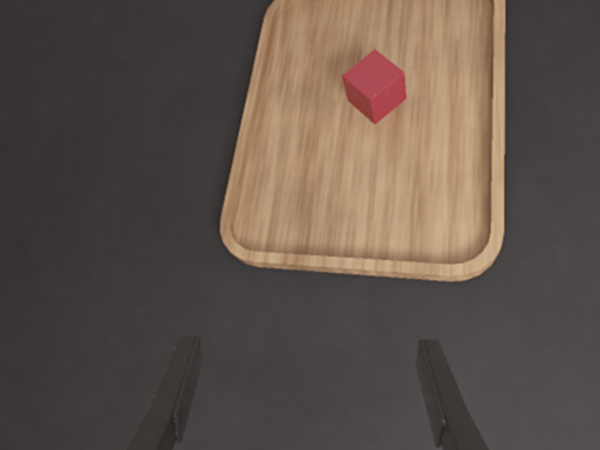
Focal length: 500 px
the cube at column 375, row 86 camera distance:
38 centimeters
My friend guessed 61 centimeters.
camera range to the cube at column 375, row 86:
38 centimeters
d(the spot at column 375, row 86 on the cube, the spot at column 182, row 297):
22 centimeters
